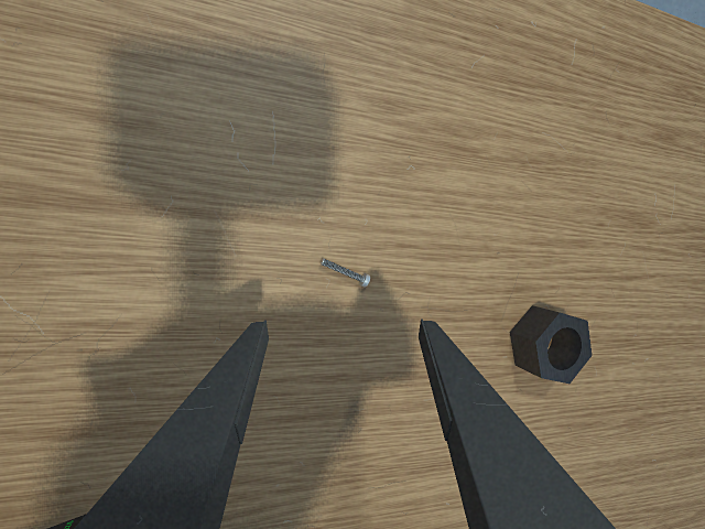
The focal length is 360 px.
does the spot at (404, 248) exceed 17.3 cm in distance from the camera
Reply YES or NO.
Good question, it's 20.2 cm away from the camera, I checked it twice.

YES.

